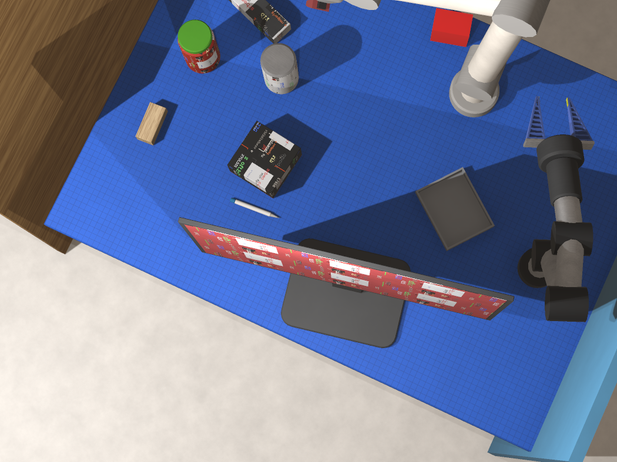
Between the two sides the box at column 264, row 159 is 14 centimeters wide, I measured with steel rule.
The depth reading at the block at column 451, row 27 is 318 centimeters.
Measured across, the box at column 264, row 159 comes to 14 centimeters.
